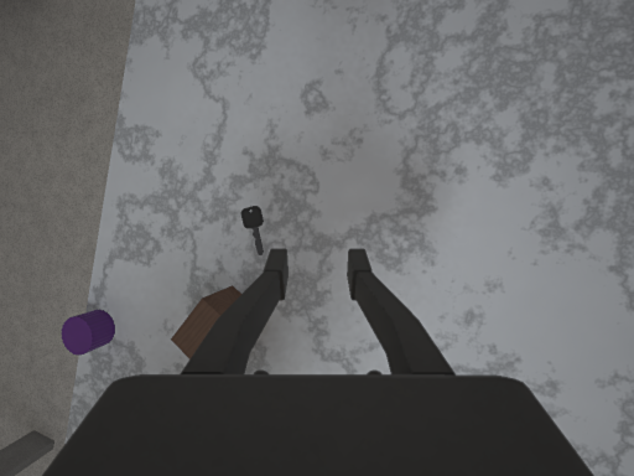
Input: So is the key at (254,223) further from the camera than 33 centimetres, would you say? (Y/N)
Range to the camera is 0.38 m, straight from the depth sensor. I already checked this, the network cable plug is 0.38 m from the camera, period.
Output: Y
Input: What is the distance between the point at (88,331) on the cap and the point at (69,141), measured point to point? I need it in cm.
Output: 184.5 centimetres
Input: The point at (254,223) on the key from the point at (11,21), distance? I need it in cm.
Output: 262.9 centimetres
